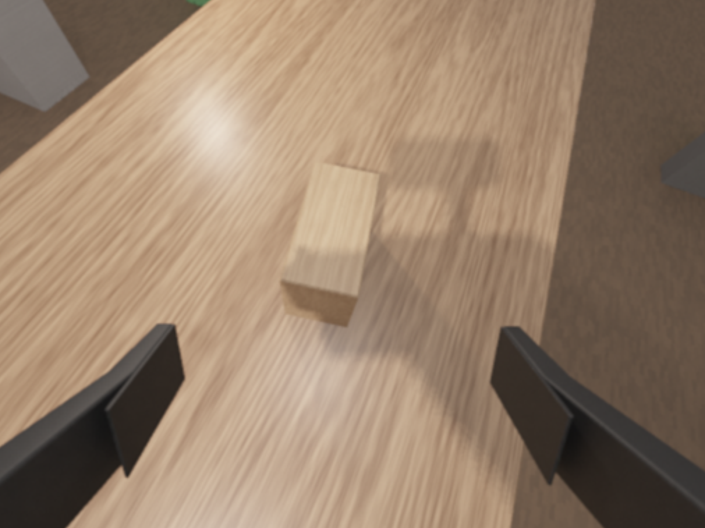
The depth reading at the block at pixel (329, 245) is 10 in.
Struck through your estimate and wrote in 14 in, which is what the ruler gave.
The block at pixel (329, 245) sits 14 in from the camera.
